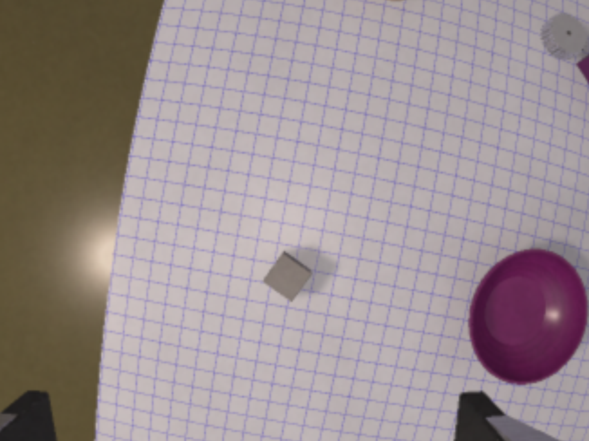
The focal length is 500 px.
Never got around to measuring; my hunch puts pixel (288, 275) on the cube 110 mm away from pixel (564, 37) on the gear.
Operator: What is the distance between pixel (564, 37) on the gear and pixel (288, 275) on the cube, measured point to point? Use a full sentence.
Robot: Taking depth into account, pixel (564, 37) on the gear and pixel (288, 275) on the cube are 352 mm apart.
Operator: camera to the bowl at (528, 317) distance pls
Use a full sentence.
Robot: Seen from the camera, the bowl at (528, 317) lies at a depth of 437 mm.
